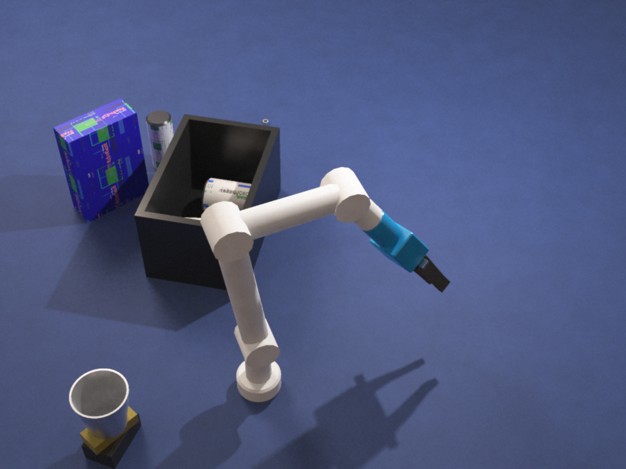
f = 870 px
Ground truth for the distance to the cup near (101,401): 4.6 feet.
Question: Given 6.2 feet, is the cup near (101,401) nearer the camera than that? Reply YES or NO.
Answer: YES

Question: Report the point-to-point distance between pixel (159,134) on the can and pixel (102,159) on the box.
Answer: 0.5 feet

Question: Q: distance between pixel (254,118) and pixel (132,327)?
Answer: 2.1 feet

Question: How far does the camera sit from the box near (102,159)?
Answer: 5.6 feet

